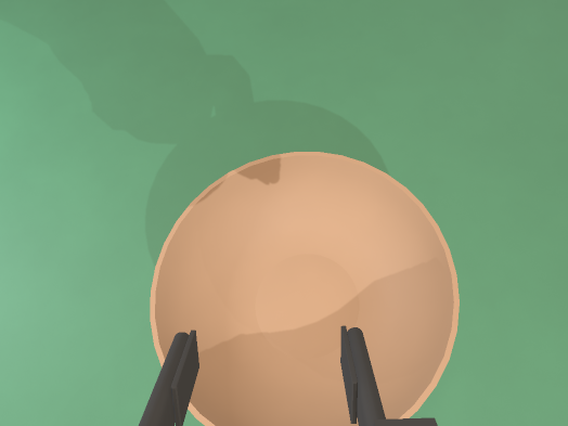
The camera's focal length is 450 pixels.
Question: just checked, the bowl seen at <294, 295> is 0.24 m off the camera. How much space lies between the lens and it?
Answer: 0.24 m.

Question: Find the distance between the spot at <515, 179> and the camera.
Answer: 0.25 m.

